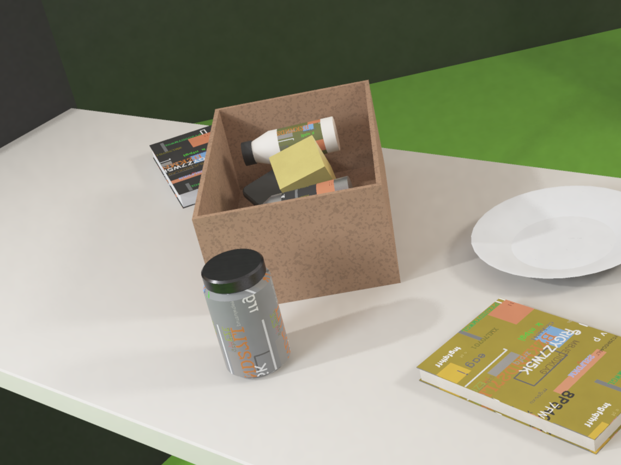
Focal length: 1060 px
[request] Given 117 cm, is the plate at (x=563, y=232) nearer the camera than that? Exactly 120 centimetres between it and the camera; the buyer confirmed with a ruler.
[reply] nope
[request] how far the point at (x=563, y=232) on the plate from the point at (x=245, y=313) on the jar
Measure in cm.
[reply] 39.2 cm
